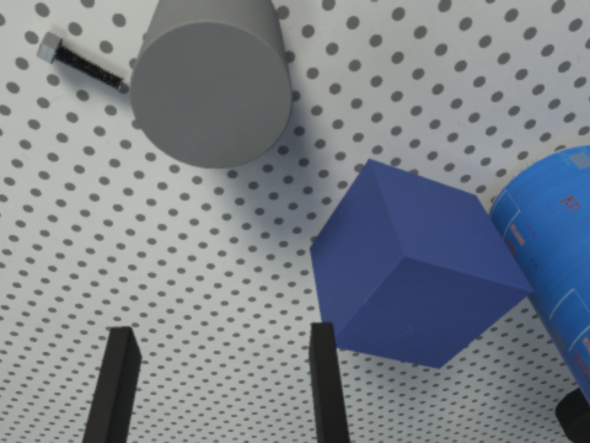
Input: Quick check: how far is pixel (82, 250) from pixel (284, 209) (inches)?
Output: about 4 in
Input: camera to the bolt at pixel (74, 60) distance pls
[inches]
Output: about 6.2 in
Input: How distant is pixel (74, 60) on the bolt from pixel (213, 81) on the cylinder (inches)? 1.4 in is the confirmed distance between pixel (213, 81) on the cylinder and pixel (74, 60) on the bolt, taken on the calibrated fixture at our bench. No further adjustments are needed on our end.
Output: 1.4 in
